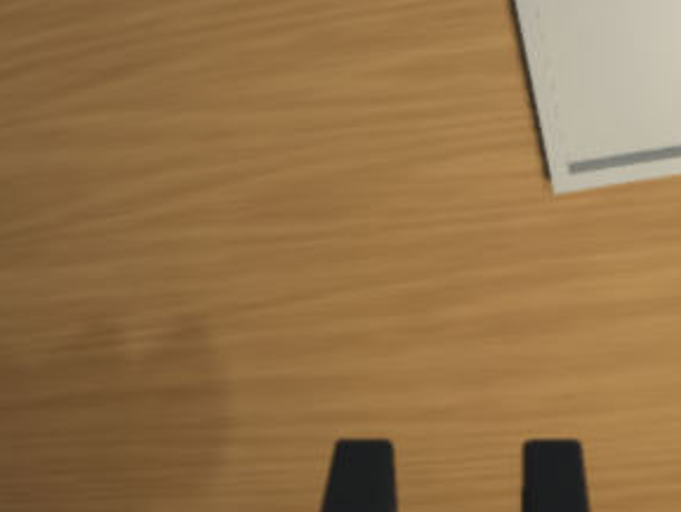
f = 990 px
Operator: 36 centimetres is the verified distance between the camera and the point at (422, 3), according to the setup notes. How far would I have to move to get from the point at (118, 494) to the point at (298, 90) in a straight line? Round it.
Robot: 25 centimetres
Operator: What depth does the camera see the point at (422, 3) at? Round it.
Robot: 36 centimetres
